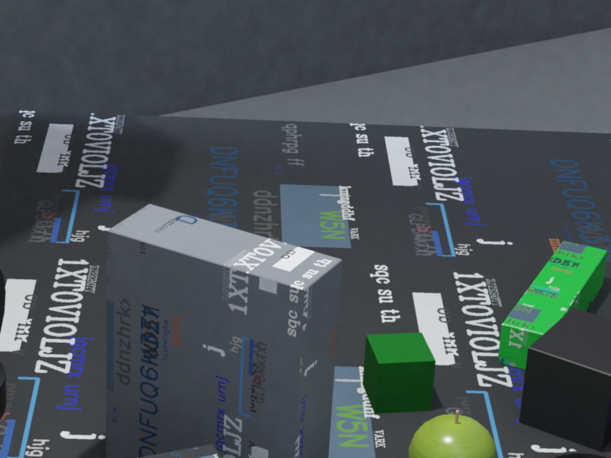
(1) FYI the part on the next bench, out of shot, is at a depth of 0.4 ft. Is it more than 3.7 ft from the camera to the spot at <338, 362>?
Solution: yes
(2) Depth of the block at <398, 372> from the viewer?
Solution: Roughly 4.6 ft.
